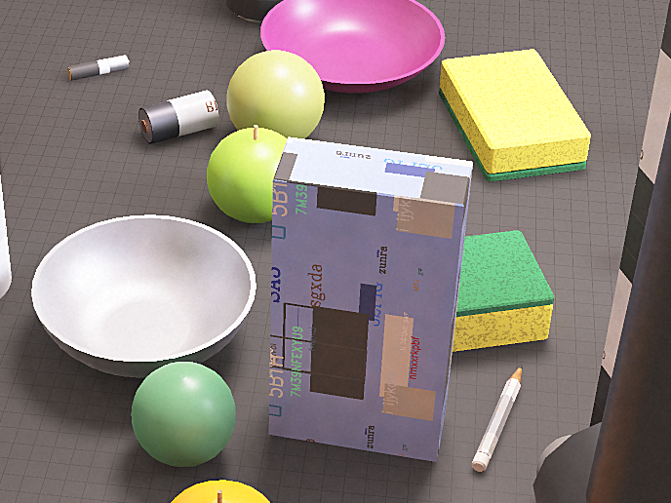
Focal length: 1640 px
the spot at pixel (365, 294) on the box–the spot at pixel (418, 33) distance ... 42.3 cm
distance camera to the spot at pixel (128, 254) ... 100.4 cm
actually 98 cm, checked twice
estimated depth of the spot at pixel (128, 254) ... 98 cm
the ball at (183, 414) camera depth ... 84 cm
